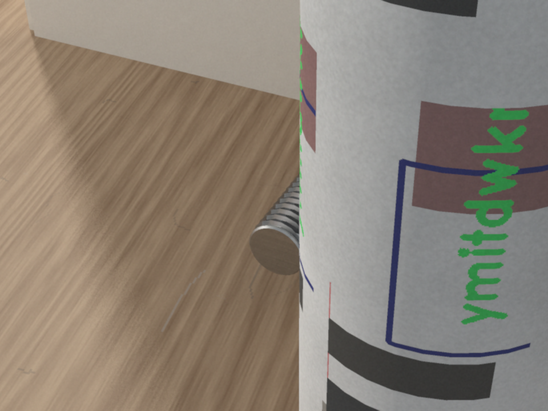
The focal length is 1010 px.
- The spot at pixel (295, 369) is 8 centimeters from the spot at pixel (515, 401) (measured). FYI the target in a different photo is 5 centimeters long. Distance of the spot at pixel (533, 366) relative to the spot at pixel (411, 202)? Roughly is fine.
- It comes to 4 centimeters.
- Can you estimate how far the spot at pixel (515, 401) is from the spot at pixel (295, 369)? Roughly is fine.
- That's given as 8 centimeters.
